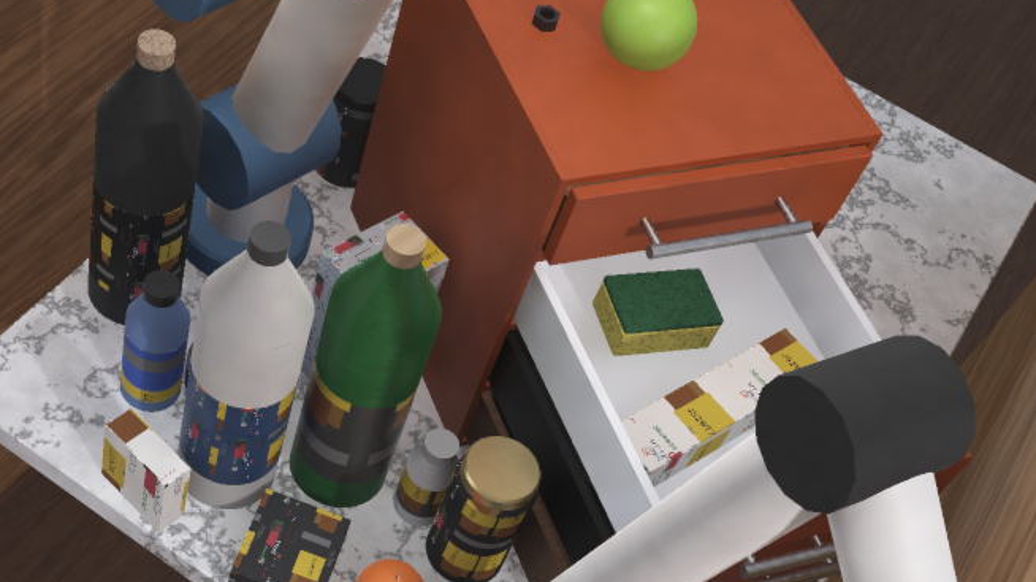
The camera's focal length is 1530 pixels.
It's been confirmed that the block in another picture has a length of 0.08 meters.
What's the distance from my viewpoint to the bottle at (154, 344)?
About 1.29 meters.
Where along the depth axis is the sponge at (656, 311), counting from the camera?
About 1.24 meters.
